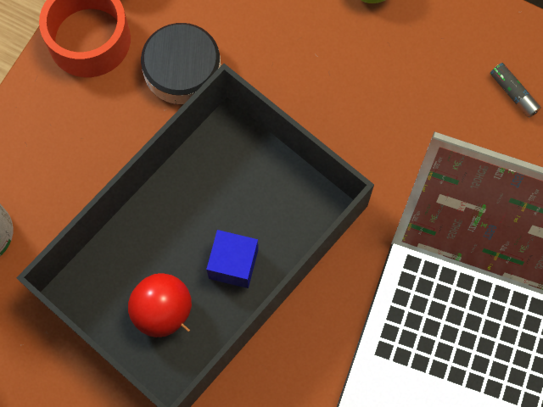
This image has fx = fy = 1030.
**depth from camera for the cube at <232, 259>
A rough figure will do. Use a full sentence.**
The camera is separated from the cube at <232, 259> by 103 centimeters.

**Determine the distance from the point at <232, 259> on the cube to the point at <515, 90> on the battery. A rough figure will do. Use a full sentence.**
The Euclidean distance from the point at <232, 259> on the cube to the point at <515, 90> on the battery measures 36 centimeters.

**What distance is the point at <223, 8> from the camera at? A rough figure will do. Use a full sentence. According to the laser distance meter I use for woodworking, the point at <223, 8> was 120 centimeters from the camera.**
In camera coordinates, the point at <223, 8> has a depth of 120 centimeters.

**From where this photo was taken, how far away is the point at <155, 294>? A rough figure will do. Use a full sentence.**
Seen from the camera, the point at <155, 294> lies at a depth of 103 centimeters.

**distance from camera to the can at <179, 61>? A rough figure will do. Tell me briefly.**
The scene depth at the can at <179, 61> is 114 centimeters.

